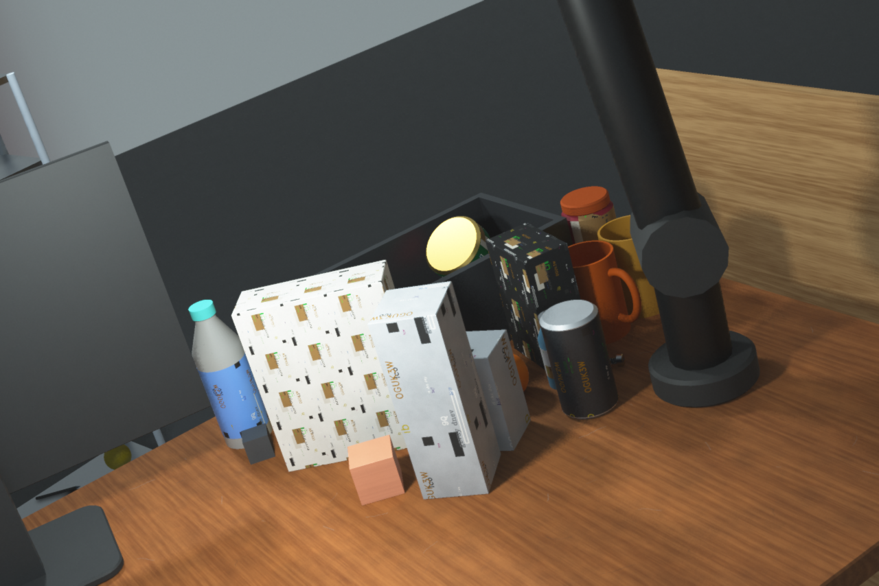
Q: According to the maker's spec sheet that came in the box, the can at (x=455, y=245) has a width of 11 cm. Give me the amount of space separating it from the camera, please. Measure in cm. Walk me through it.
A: Actual size ≈ 11.0 cm (from the question)
Edges: (425, 258), (483, 228)
Size in pixels = √((483 − 425)² + (258 − 228)²) = 65 px
Focal length ≈ 1320 px
Distance from the camera = focal length × actual size / size in pixels = 1320 × 11.0 / 65 = 223.4 cm
